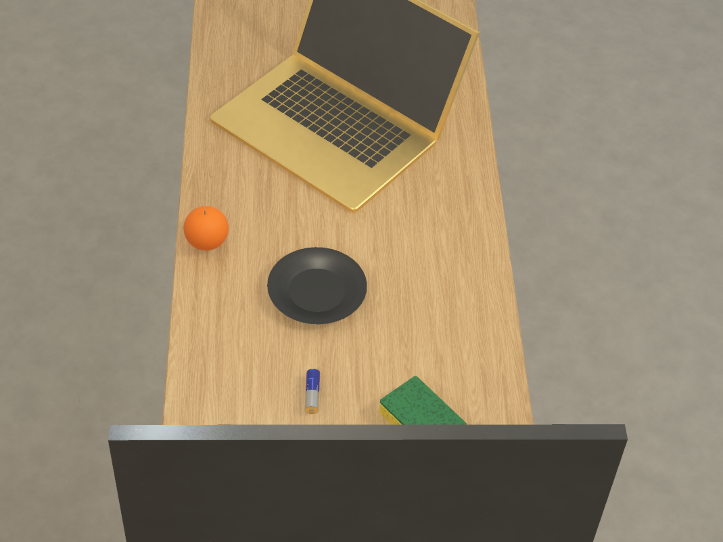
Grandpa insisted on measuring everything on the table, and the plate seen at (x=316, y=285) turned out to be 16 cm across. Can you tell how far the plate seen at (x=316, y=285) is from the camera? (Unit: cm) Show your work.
True size = 16.0 cm, as given
Edge pixels: (267, 285), (366, 285)
Size in the image = 366 - 267 = 99 px
Focal length ≈ 1360 px
Distance from the camera = focal length * true size / size in the image = 1360 * 16.0 / 99 = 219.8 cm
